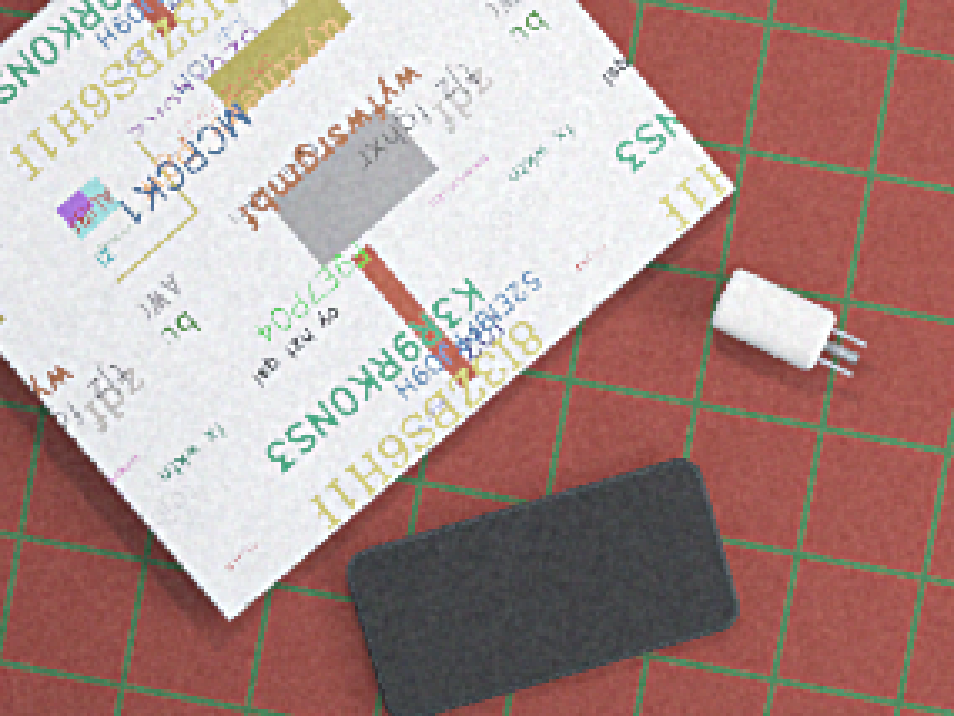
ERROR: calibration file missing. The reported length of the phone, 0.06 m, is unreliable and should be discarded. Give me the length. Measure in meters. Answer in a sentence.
Along its longest axis, the phone measures 0.14 m.
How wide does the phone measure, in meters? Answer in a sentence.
In reality, the phone is 0.07 m wide.
